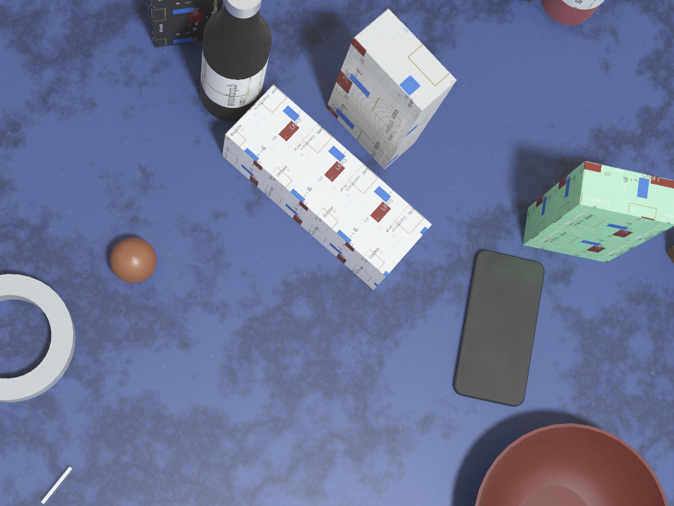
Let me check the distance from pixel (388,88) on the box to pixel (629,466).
419mm
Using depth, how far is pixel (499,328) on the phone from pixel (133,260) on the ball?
357mm
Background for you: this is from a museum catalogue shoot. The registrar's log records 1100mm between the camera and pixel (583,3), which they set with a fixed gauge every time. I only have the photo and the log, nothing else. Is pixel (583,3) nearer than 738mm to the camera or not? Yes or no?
no
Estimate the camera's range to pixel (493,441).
1050mm
